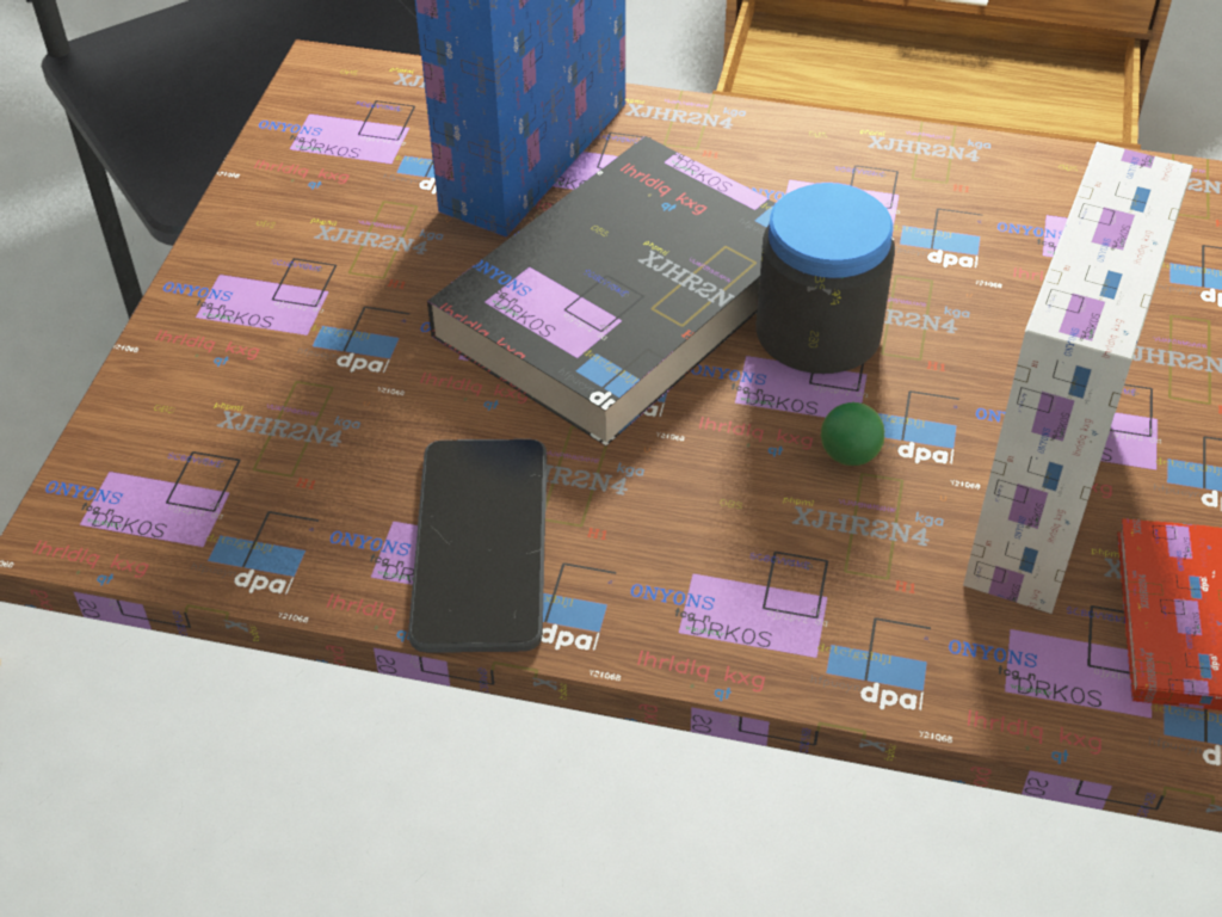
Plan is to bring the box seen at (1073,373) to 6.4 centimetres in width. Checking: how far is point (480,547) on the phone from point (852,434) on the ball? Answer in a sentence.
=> The Euclidean distance from point (480,547) on the phone to point (852,434) on the ball measures 23.7 centimetres.
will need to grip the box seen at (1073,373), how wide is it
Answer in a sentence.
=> The physical width of the box seen at (1073,373) comes out to 5.2 centimetres.
